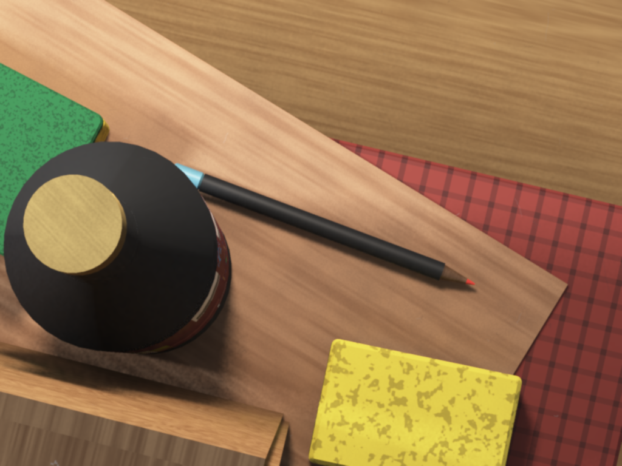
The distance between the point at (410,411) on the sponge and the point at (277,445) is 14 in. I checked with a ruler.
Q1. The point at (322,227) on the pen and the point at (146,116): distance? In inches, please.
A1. 5.2 in

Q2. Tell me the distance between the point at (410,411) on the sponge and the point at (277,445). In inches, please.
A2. 14 in

